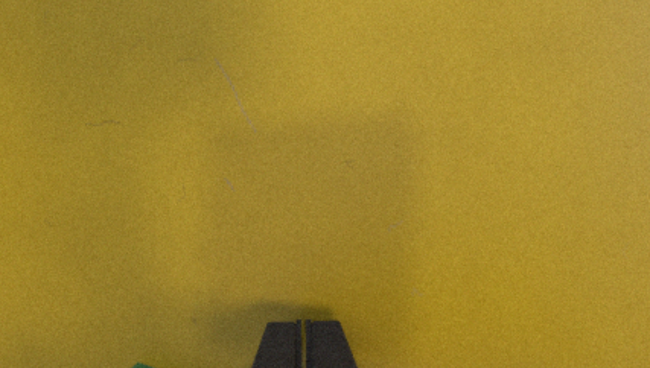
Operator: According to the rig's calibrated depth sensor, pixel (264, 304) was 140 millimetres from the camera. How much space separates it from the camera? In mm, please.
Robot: 140 millimetres
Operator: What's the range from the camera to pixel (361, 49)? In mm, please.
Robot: 120 millimetres
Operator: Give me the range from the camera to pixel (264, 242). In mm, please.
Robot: 137 millimetres
